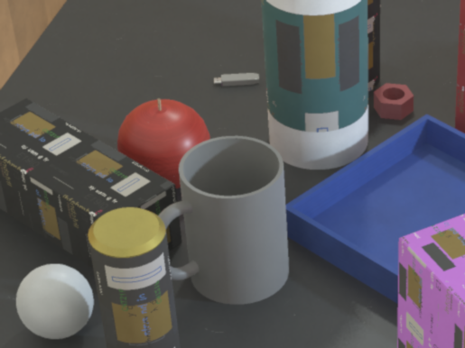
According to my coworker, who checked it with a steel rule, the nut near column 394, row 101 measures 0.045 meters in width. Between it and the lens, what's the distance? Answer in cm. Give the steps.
True size ≈ 4.5 cm (your figure)
Opposite edges: (374, 101), (413, 101)
Size in pixels = 413 − 374 = 39 px
Focal length ≈ 1500 px
Depth = focal length × true size ÷ size in pixels = 1500 × 4.5 ÷ 39 = 173.1 cm
